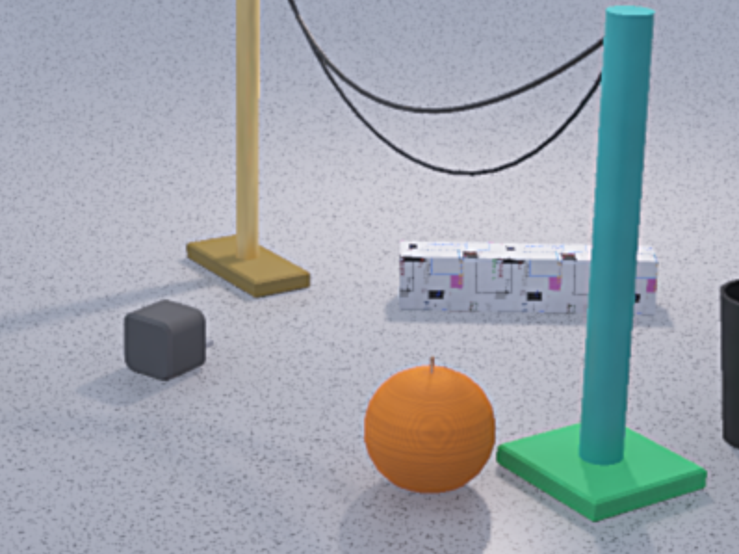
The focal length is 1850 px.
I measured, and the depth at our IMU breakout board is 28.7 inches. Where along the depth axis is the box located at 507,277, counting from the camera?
56.4 inches
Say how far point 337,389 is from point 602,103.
12.6 inches
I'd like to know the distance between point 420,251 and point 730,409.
12.7 inches
